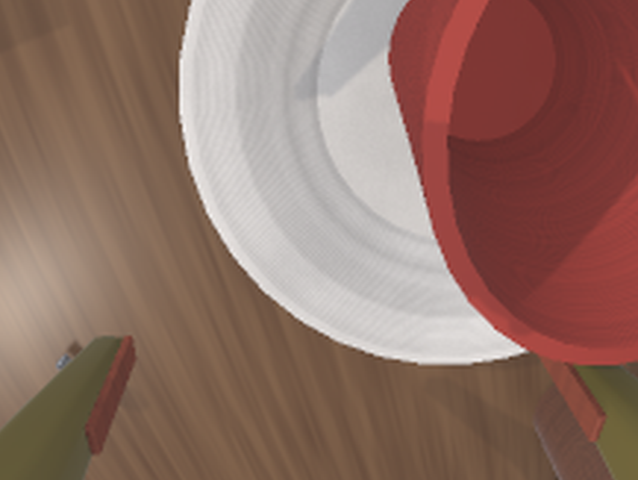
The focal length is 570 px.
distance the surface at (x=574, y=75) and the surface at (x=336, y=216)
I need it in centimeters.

7.4 centimetres

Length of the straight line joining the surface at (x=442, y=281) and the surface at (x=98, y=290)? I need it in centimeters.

10.5 centimetres

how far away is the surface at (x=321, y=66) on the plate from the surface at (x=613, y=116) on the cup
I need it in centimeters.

7.3 centimetres

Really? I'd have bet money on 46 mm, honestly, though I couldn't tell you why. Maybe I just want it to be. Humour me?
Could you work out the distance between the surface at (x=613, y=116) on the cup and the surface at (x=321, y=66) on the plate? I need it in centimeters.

7.3 centimetres

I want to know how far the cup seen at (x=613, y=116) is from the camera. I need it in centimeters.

11.7 centimetres

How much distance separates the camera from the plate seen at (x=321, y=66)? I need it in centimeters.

14.3 centimetres

